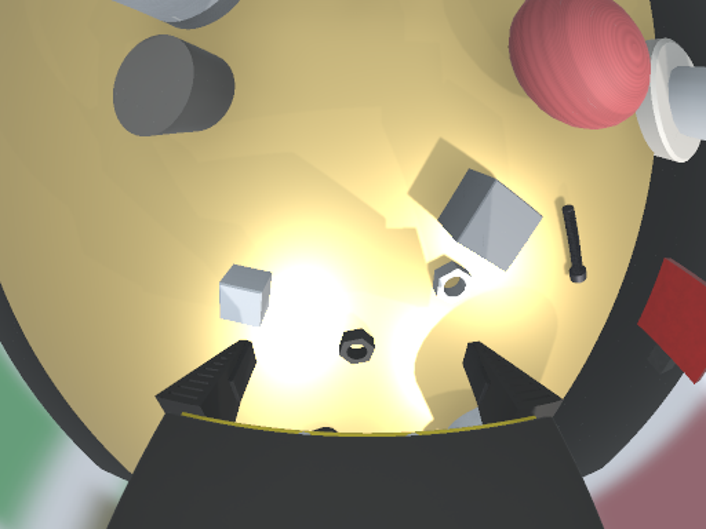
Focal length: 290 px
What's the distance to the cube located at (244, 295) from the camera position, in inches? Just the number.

5.4

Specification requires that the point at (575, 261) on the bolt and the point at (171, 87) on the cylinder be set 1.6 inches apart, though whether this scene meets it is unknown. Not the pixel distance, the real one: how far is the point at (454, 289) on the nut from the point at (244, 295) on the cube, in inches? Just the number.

4.4

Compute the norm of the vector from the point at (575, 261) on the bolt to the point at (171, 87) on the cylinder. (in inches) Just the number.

8.8

